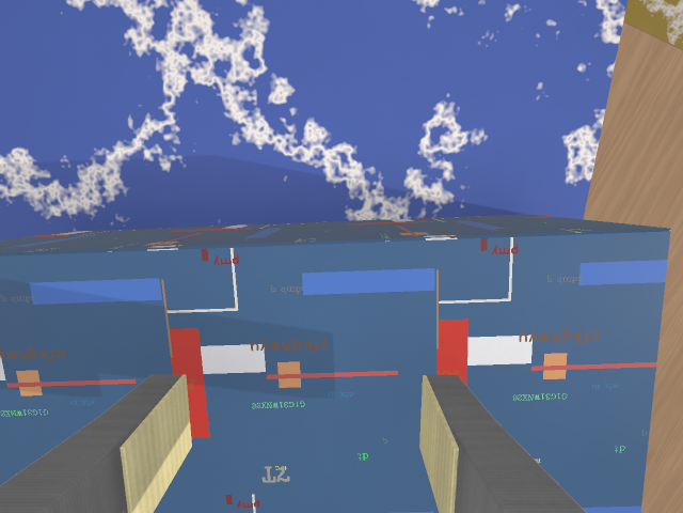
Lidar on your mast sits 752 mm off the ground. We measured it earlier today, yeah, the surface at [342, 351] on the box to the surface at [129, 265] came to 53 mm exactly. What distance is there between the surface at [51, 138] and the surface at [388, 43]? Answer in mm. approx. 137 mm
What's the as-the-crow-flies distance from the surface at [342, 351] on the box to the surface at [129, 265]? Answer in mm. 53 mm
